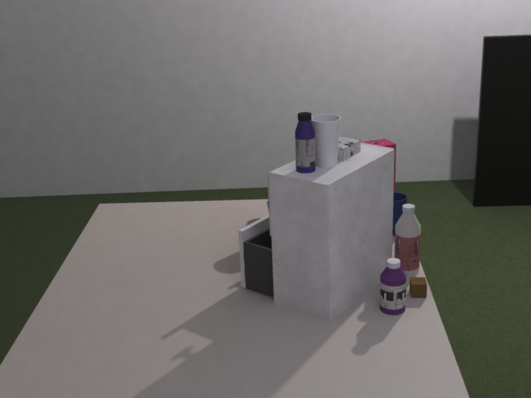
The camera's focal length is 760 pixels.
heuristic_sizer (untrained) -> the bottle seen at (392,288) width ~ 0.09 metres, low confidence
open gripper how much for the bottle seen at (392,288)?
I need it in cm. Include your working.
Depth ~ 173.4 cm
Edges: (380, 286), (405, 286)
Size in the image = 405 - 380 = 25 px
Actual size = depth * size in the image / focal length = 173.4 * 25 / 760 = 5.7 cm
